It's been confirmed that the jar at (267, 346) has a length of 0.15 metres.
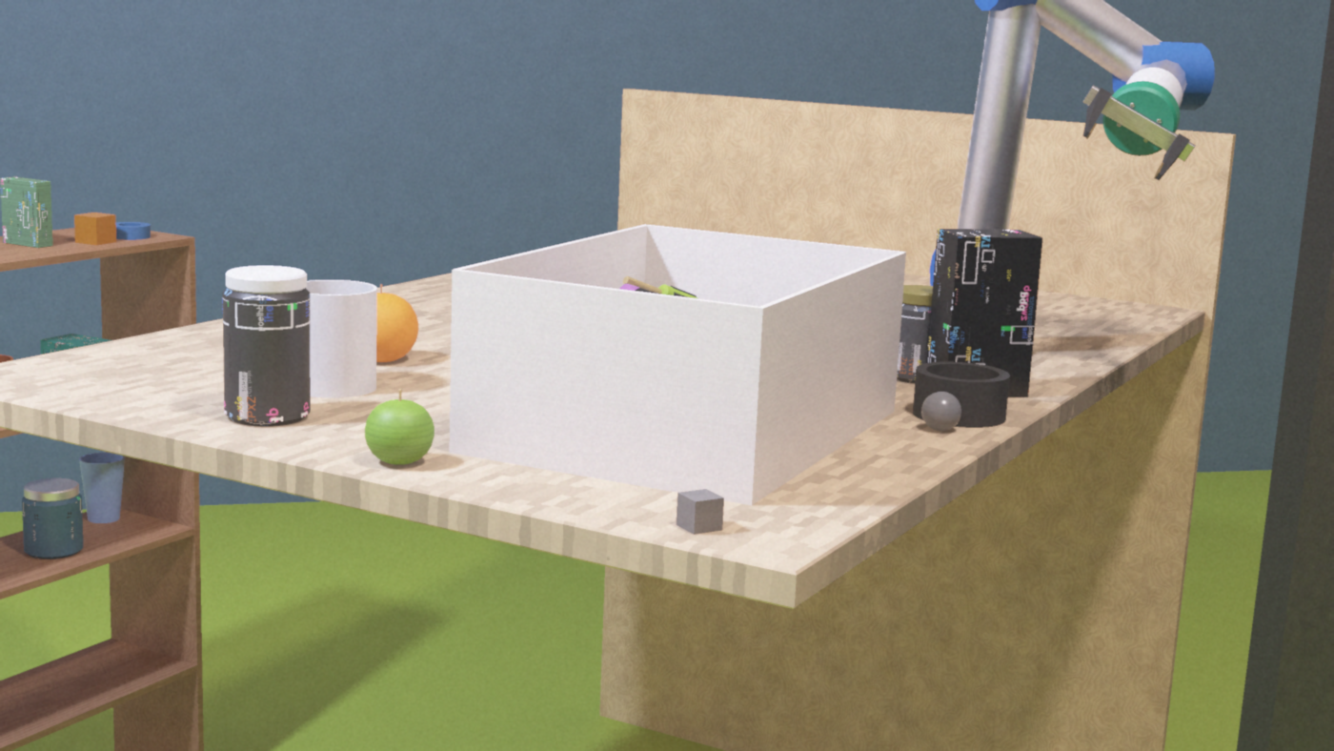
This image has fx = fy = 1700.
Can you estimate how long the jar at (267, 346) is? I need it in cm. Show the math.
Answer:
True size = 15.0 cm (from the question)
There's nothing to calculate: the length is 15.0 cm.
